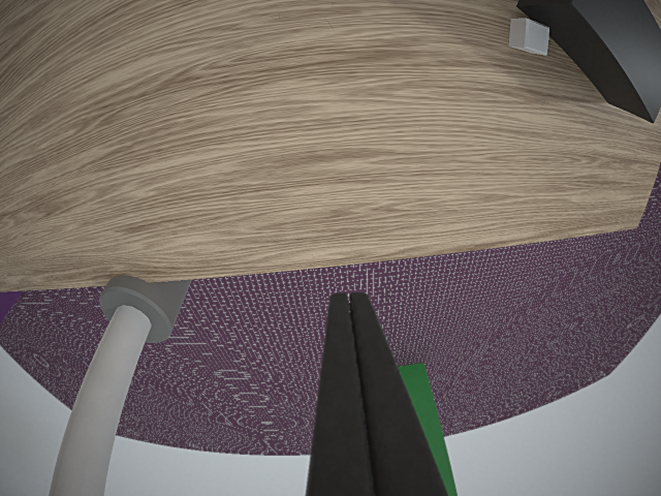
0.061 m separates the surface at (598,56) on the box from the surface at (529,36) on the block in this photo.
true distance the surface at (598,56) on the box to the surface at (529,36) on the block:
0.061 m
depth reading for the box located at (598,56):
0.124 m
